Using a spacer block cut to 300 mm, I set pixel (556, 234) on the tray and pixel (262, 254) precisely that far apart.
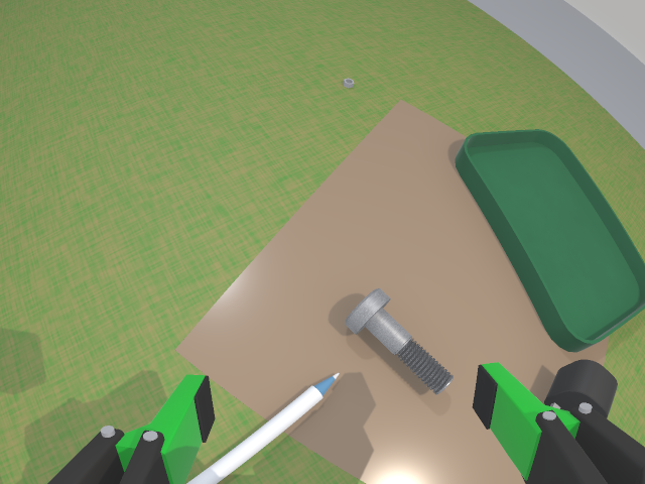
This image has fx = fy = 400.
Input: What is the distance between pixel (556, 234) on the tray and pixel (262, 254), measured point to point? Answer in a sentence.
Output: The straight-line distance between pixel (556, 234) on the tray and pixel (262, 254) is 300 mm.
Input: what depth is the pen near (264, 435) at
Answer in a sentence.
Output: The pen near (264, 435) is at a depth of 226 mm.
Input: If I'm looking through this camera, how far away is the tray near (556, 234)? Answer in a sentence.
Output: The distance from the camera to the tray near (556, 234) is 368 mm.
